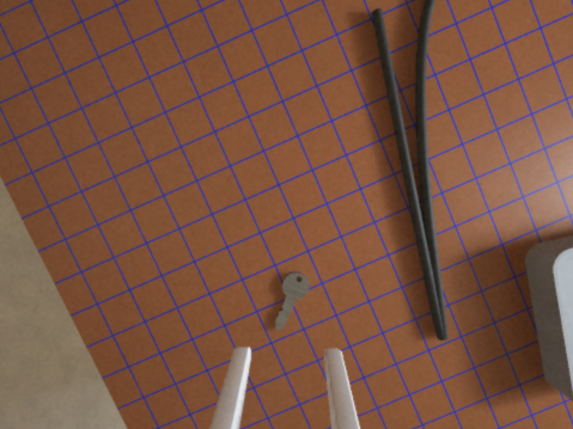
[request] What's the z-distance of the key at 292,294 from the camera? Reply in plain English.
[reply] Roughly 200 mm.
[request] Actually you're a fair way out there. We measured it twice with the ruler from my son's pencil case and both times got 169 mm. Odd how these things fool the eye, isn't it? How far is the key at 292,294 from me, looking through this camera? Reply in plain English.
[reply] Depth: 169 mm.
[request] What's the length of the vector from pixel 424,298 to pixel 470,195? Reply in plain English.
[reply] I get 67 mm.
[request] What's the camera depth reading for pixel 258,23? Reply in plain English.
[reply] Depth: 159 mm.
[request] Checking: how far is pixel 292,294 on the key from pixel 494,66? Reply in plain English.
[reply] Straight line: 176 mm.
